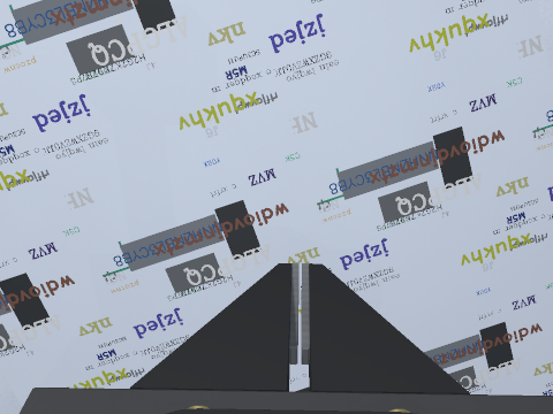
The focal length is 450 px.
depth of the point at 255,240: 15.5 cm
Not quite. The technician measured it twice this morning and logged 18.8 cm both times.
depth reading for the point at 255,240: 18.8 cm
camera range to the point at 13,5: 16.3 cm
